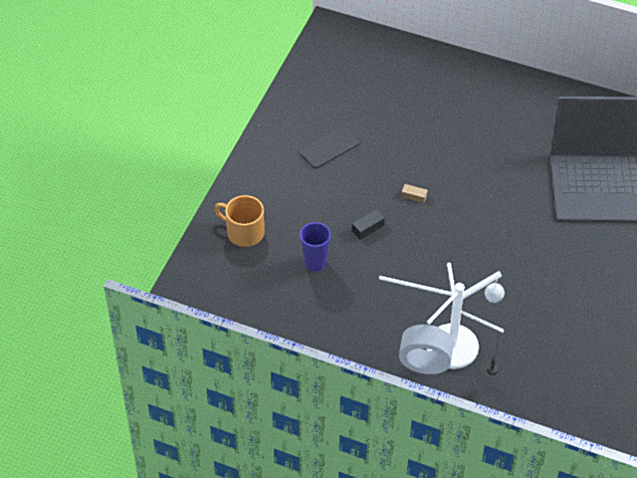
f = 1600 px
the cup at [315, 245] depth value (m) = 3.6
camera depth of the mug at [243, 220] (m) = 3.77
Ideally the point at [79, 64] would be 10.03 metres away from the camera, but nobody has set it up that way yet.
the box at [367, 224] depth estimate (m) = 3.73
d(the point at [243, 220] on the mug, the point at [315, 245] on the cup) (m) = 0.25
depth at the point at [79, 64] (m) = 5.16
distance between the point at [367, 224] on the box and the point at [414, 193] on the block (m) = 0.15
